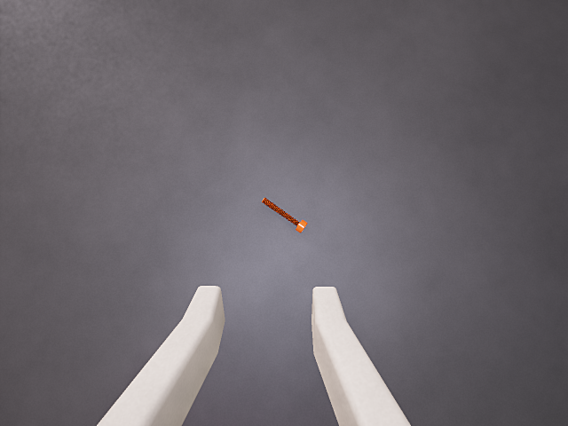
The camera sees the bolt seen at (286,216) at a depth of 20.7 centimetres.
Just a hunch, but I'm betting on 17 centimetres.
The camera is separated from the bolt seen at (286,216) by 20.7 centimetres.
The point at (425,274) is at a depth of 20.8 centimetres.
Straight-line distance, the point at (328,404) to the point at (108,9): 28.8 centimetres.
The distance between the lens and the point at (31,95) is 22.3 centimetres.
